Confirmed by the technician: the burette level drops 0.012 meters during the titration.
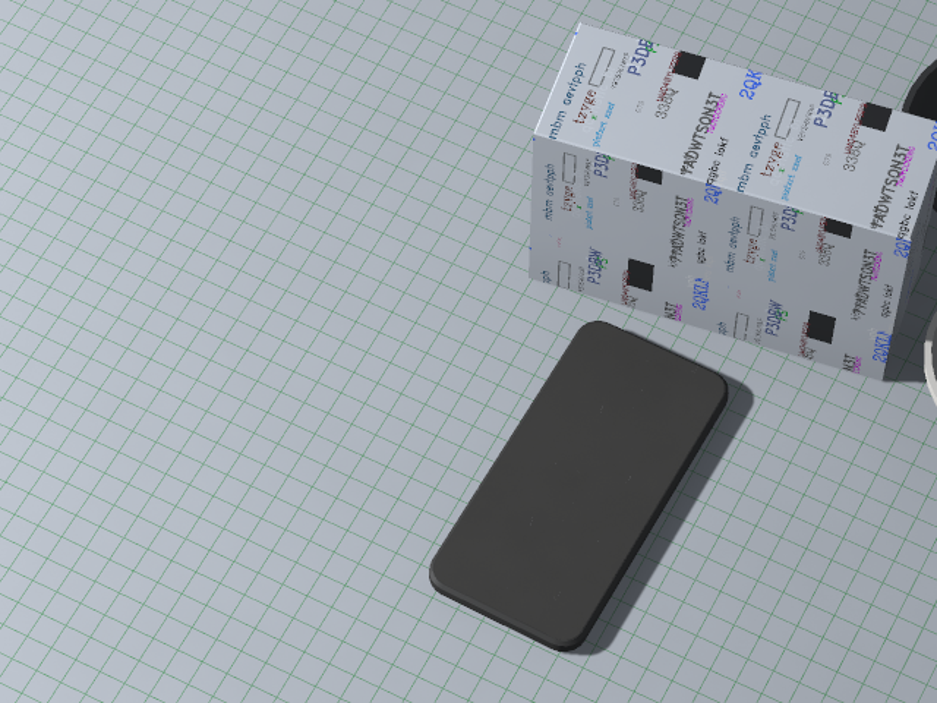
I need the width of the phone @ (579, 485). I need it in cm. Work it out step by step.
Depth ≈ 136.4 cm
Endpoints: (508, 441), (652, 528)
Apparent span = √((652 − 508)² + (528 − 441)²) = 168 px
Focal length ≈ 3290 px
Real span = depth × apparent span / focal length = 136.4 × 168 / 3290 = 7.0 cm
